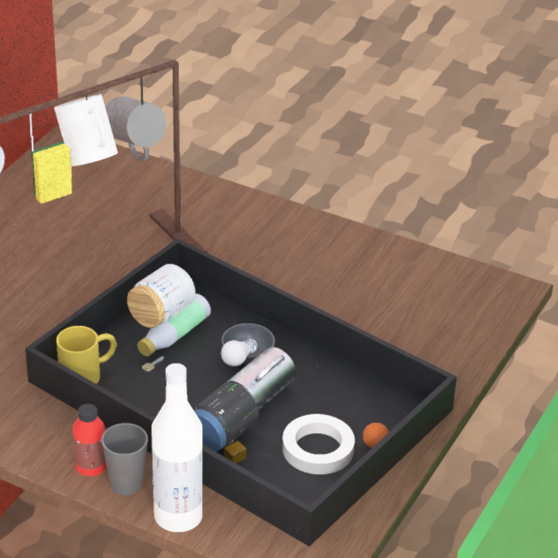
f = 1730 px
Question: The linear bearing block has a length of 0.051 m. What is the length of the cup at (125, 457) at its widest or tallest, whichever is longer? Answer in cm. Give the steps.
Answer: Distance from the camera ≈ 274.3 cm
Endpoints: (121, 424), (135, 492)
Apparent size = √((135 - 121)² + (492 - 424)²) = 69 px
Real size = distance from the camera · apparent size / focal length = 274.3 · 69 / 1730 = 10.9 cm
